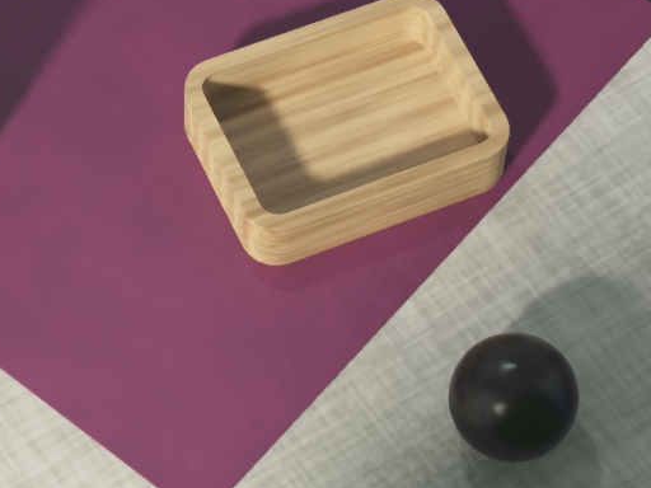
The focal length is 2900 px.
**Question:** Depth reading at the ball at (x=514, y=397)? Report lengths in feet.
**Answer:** 4 ft, roughly.

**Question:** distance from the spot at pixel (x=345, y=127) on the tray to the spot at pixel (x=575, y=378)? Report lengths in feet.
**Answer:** About 0.6 ft apart.

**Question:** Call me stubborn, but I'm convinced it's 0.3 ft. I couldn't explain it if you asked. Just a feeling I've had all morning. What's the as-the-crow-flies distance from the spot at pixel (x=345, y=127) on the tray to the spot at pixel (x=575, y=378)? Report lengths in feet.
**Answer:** About 0.6 ft apart.

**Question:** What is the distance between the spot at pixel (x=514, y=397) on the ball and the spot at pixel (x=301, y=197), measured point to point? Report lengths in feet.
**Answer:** ~0.5 ft

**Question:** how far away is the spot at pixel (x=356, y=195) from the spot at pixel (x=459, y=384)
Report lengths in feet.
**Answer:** approx 0.4 ft

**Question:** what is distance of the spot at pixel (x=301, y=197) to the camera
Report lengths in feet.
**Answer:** 4.3 ft or so.

